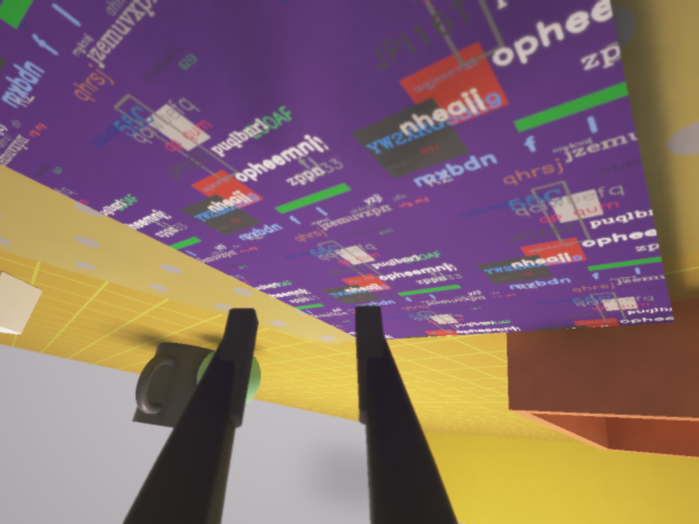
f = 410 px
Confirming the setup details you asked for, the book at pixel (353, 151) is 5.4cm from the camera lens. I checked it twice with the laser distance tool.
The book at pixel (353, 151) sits 5.4cm from the camera.
